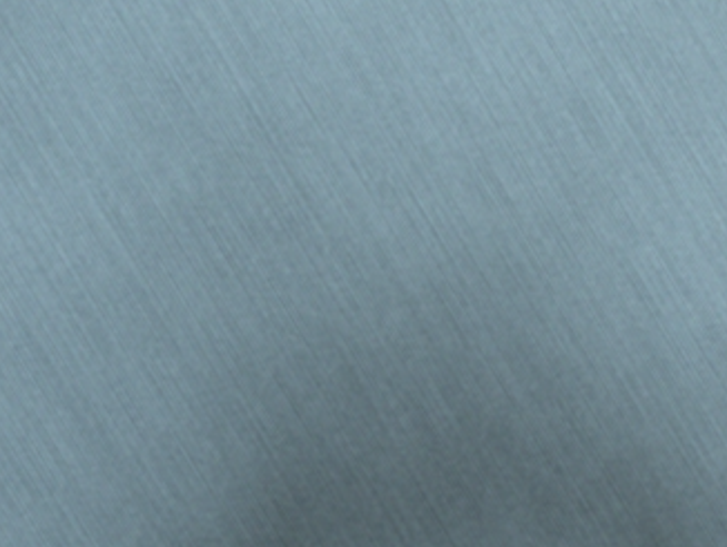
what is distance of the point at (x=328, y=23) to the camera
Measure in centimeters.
14.8
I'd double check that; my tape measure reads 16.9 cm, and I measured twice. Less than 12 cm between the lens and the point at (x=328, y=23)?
Nope
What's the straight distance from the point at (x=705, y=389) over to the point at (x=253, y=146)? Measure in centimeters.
8.6
